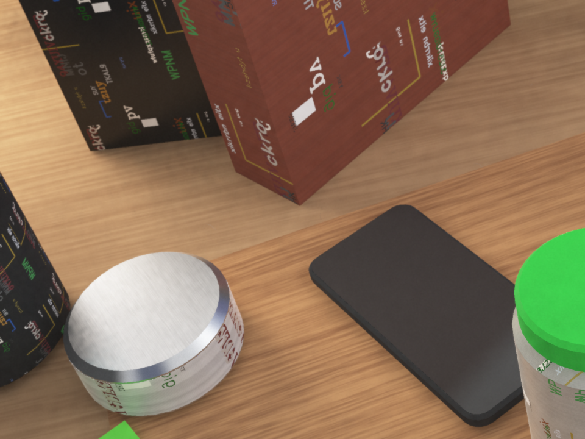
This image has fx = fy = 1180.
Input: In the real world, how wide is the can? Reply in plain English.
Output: 82 millimeters
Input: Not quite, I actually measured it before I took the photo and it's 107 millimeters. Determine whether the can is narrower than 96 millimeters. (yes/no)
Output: No
